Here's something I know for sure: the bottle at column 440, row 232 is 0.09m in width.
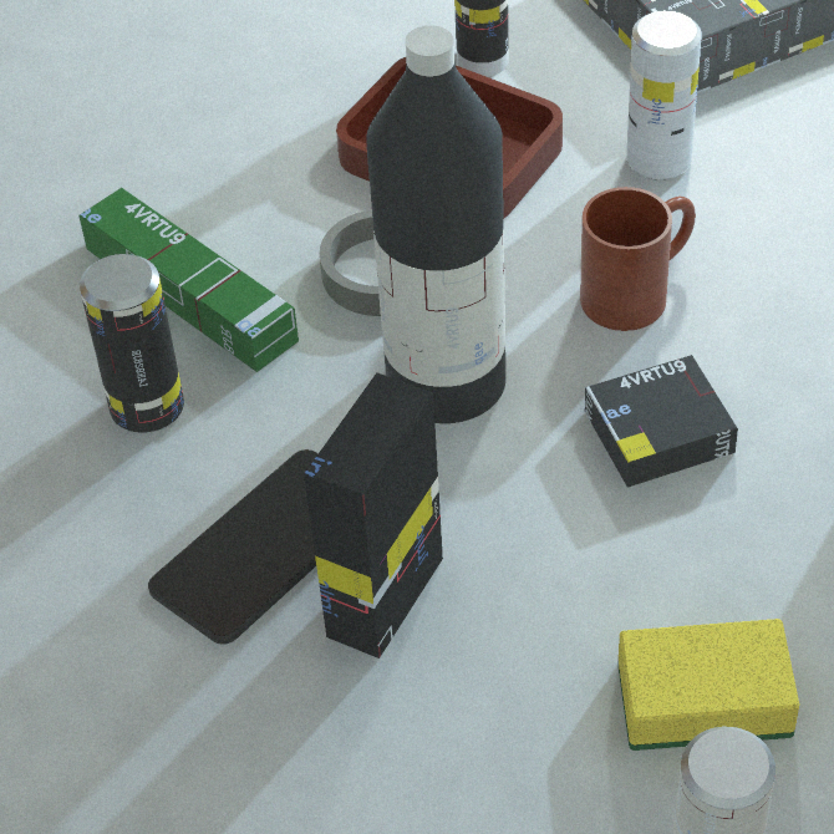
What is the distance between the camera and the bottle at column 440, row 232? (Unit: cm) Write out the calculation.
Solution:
True size ≈ 9.0 cm (as stated)
Edge pixels: (374, 225), (503, 223)
Size in the image = sqrt((503 - 374)^2 + (225 - 223)^2) = 129 px
Focal length ≈ 2000 px
Distance from the camera = focal length * true size / size in the image = 2000 * 9.0 / 129 = 139.5 cm
